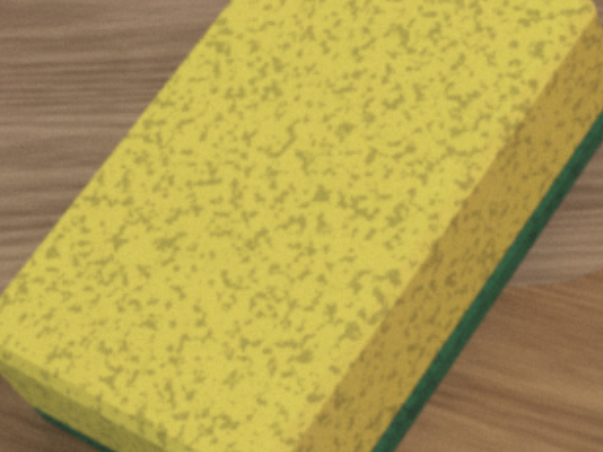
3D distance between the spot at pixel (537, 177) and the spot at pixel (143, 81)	10.5 cm
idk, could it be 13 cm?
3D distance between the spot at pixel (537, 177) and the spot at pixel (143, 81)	10.5 cm
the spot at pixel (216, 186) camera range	34.8 cm
